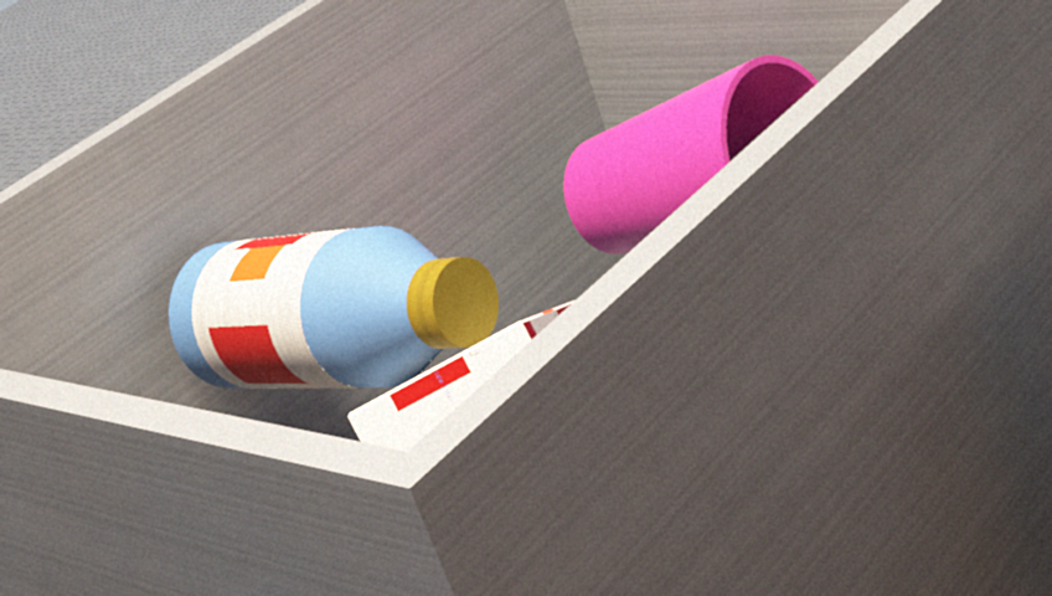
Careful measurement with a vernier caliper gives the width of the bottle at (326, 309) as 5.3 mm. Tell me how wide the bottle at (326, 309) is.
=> It looks closer to 5.3 cm, so I'd double-check that 5.3 mm.
